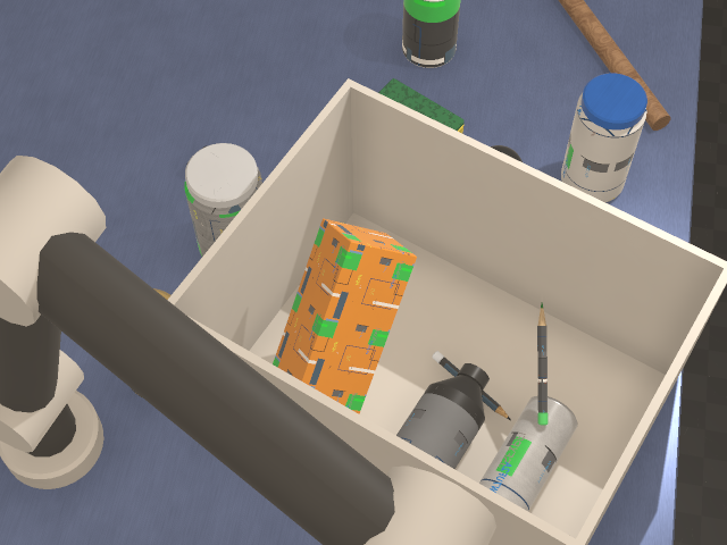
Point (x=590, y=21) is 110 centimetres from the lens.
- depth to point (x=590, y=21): 110 centimetres
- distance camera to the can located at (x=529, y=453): 85.4 centimetres
